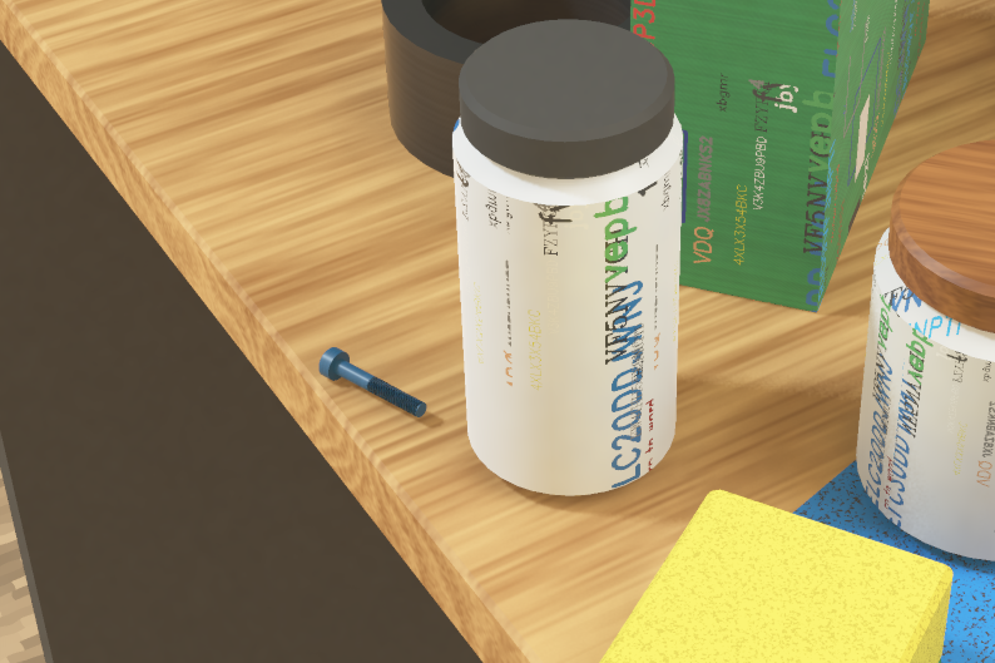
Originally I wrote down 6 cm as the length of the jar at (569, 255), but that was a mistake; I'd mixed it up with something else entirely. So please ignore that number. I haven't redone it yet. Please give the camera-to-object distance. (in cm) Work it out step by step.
Physical span ≈ 13.4 cm
Edge pixels: (567, 19), (567, 495)
Span in pixels = 495 − 19 = 476 px
Focal length ≈ 2230 px
Distance from the camera = focal length × physical span ÷ span in pixels = 2230 × 13.4 ÷ 476 = 62.8 cm
